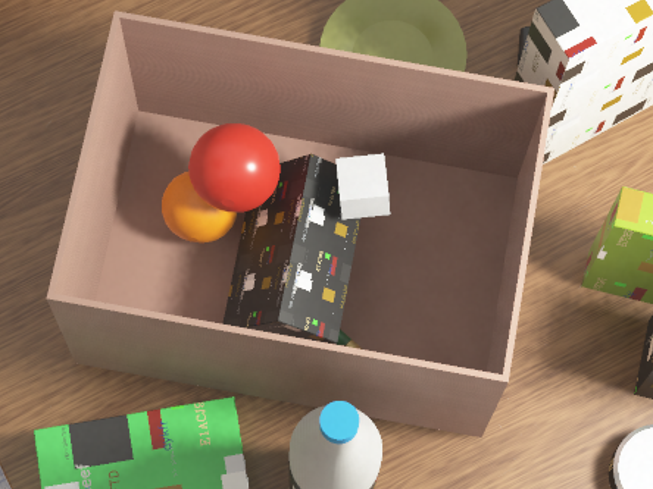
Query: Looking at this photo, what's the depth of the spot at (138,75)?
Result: 1.73 m
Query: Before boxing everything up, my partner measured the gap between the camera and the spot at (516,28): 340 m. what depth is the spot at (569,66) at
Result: 1.56 m
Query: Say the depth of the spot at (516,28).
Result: I think there's been a mix-up: it looks like 1.85 m, not 340 m.
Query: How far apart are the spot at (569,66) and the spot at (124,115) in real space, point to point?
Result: 0.42 m
